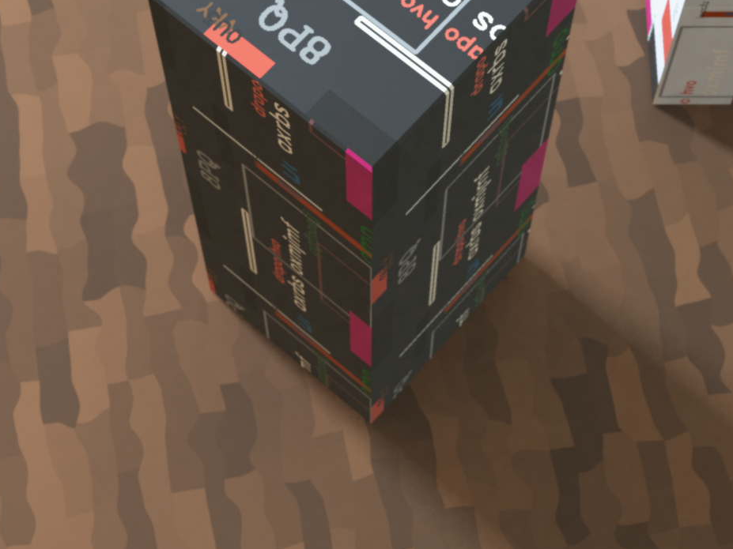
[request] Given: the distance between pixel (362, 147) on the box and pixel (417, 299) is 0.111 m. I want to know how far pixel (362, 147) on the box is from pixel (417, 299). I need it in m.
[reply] From what you told me, 0.111 m.
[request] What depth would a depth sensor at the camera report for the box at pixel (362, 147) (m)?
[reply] 0.385 m.
